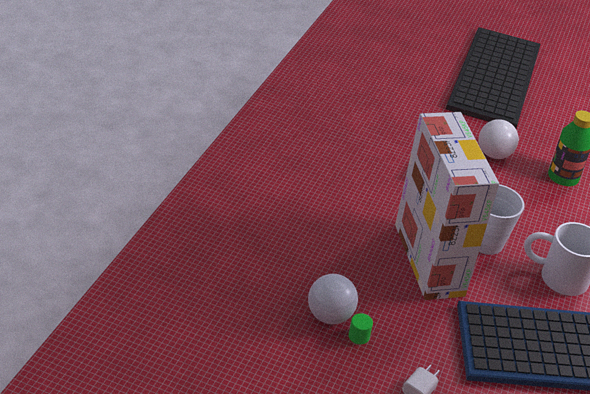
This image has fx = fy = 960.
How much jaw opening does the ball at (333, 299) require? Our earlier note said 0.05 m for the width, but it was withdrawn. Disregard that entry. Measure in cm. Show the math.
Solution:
Distance ≈ 126.2 cm
Opposite edges: (308, 299), (357, 299)
Apparent size = 357 − 308 = 49 px
Actual size = distance × apparent size / focal length = 126.2 × 49 / 960 = 6.4 cm
